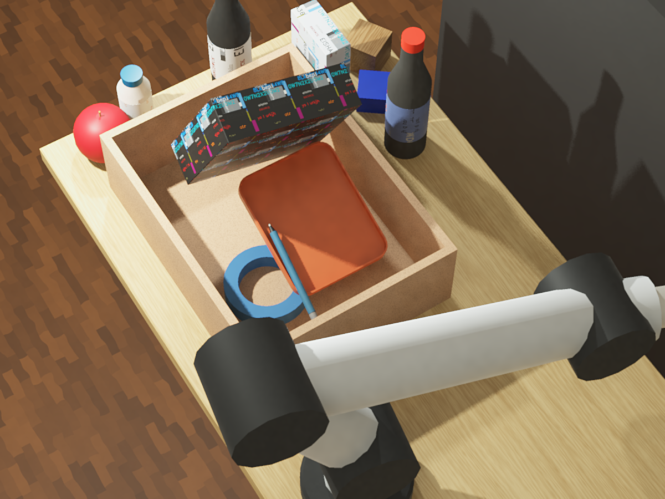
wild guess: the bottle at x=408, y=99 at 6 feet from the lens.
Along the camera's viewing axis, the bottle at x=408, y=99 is 7 feet out.
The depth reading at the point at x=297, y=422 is 5 feet.
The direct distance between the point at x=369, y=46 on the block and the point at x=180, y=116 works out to 1 foot.
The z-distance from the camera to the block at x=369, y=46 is 7 feet.
